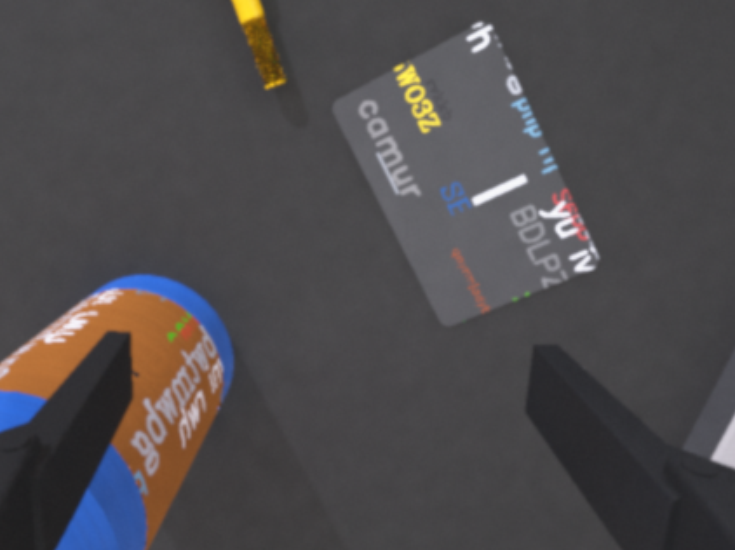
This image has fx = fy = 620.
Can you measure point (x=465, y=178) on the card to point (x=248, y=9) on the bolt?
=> 87 mm
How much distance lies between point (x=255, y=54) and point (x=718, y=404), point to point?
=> 185 mm
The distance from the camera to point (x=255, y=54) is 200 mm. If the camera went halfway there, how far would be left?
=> 100 mm
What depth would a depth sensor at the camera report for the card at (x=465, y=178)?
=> 219 mm
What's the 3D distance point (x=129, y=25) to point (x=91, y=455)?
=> 154 mm
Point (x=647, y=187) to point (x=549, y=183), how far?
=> 30 mm
